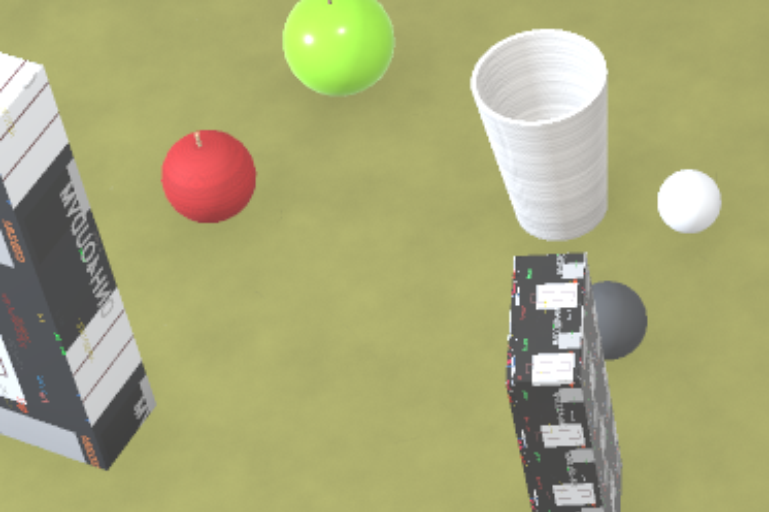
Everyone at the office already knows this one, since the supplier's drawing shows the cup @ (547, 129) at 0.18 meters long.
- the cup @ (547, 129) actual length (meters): 0.18
